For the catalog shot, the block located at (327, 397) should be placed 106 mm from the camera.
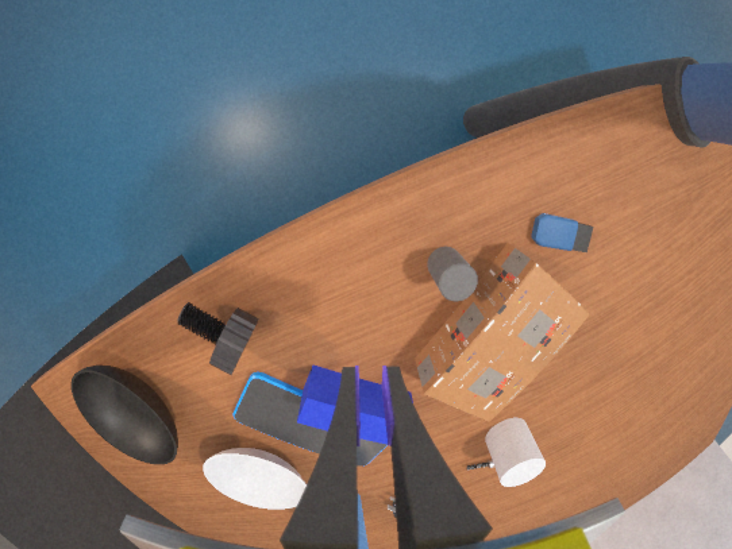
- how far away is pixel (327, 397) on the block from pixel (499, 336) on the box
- Approx. 132 mm.
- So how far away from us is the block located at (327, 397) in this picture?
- Approx. 229 mm.
